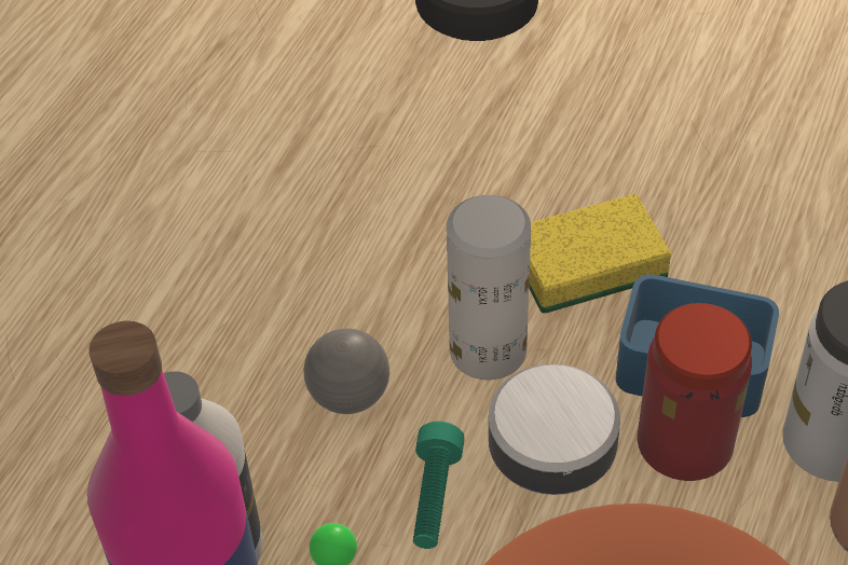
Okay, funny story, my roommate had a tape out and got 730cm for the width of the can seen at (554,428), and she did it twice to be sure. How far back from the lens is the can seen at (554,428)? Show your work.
730cm can't be right, so I'll go by the picture.
Real span ~ 8.2 cm
Edges: (489, 426), (619, 431)
Apparent span = sqrt((619 - 489)**2 + (431 - 426)**2) = 130 px
Focal length ~ 1580 px
Distance from the camera = focal length * real span / apparent span = 1580 * 8.2 / 130 = 99.7 cm
